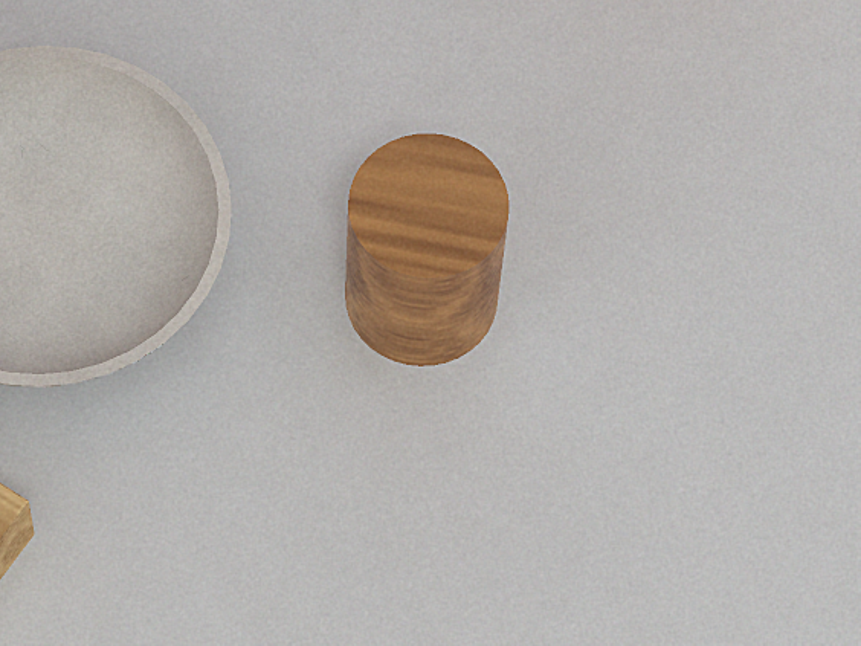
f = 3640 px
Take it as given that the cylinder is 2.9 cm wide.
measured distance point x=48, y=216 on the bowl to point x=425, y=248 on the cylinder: 8.4 cm
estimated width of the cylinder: 2.9 cm
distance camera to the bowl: 70.4 cm
